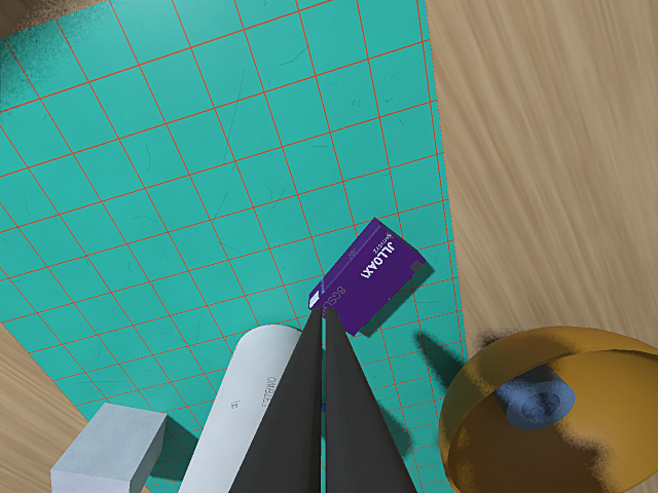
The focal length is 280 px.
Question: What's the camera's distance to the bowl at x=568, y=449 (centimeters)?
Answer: Roughly 24.6 centimeters from the viewpoint.

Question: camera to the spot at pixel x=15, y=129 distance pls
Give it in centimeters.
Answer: The camera is 16.5 centimeters from the spot at pixel x=15, y=129.

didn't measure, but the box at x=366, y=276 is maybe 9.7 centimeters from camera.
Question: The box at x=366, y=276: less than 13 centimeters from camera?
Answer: nope

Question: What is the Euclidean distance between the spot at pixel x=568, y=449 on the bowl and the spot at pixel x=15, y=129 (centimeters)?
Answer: Looks like 47.6 centimeters.

